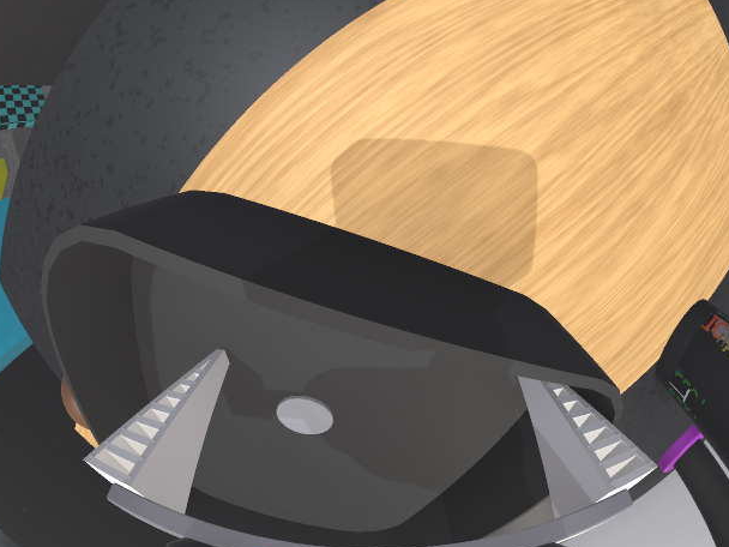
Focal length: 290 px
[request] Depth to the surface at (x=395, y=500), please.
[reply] approximately 143 millimeters
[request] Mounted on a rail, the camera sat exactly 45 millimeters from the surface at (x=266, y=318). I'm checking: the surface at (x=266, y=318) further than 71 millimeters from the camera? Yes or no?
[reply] no
